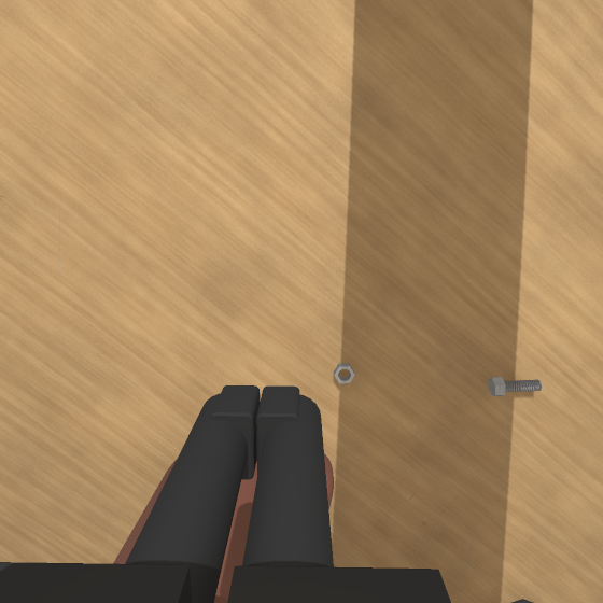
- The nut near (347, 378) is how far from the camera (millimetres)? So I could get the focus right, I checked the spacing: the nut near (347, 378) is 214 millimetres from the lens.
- 214 mm.
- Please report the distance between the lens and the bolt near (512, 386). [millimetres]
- 209 mm.
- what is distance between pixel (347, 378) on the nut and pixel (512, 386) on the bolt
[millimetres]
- 86 mm.
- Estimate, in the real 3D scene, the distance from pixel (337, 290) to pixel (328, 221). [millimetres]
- 35 mm.
